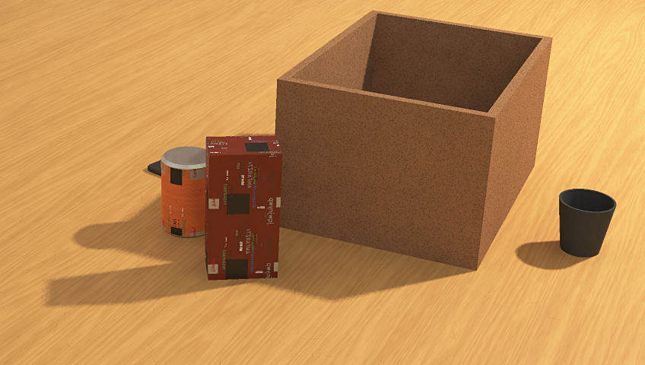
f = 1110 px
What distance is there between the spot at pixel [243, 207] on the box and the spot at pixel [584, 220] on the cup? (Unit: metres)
0.47 meters
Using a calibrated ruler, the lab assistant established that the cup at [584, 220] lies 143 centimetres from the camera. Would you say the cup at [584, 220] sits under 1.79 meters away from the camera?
yes
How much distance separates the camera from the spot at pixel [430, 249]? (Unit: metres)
1.42 meters
